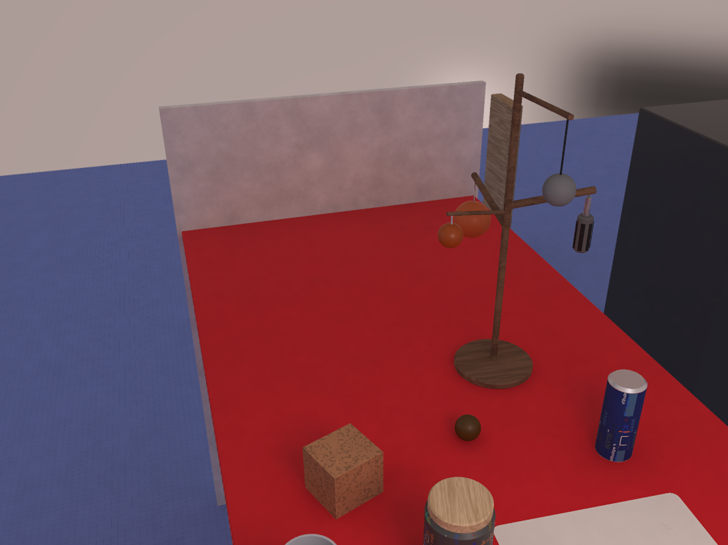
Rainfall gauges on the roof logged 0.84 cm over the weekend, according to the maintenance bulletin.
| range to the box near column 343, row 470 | 94.5 cm. |
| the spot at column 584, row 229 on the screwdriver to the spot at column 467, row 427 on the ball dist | 36.4 cm. |
